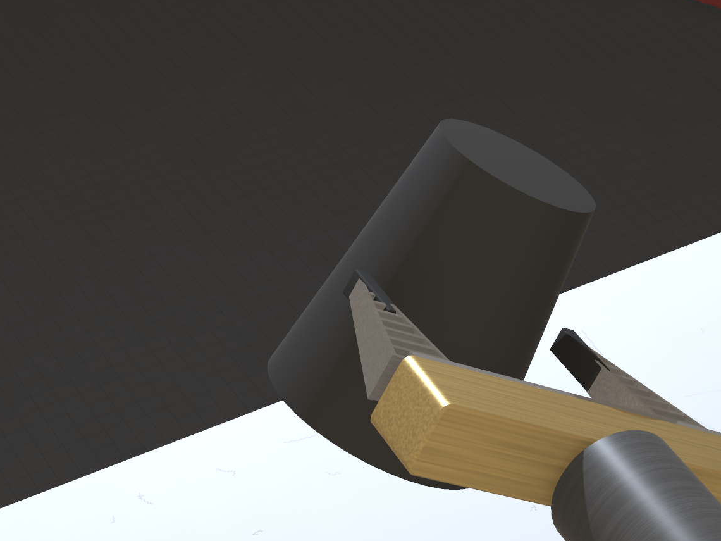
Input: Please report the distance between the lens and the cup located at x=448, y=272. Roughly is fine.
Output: 78 cm
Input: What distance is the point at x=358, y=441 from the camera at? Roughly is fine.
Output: 79 cm
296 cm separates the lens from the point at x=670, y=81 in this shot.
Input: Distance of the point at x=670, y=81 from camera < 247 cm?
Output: no
